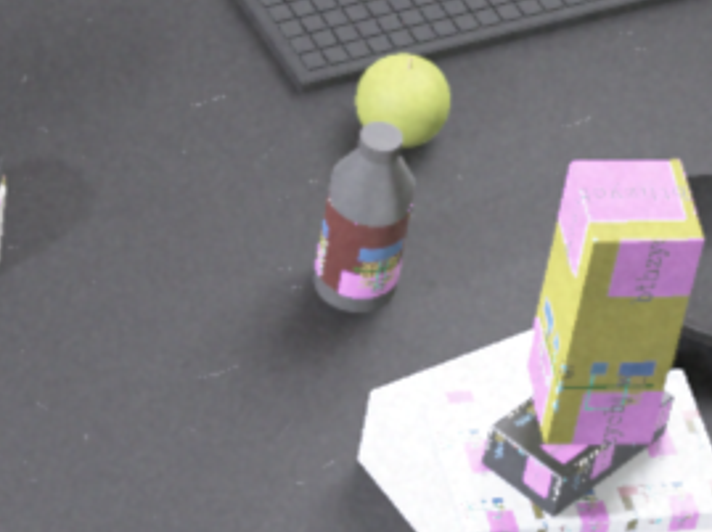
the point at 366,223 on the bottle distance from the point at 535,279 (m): 0.17
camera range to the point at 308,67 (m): 3.24
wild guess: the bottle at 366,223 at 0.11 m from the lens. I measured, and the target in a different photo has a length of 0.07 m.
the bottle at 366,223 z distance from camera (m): 3.02
